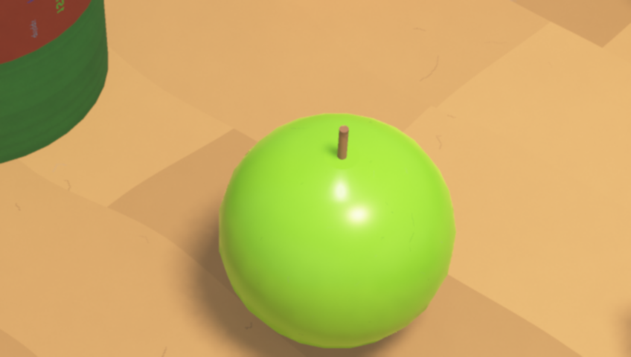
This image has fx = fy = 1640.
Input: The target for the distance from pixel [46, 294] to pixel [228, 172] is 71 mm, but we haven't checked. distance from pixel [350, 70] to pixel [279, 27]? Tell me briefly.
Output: 30 mm
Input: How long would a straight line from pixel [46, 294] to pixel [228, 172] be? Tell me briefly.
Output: I'd say 68 mm.
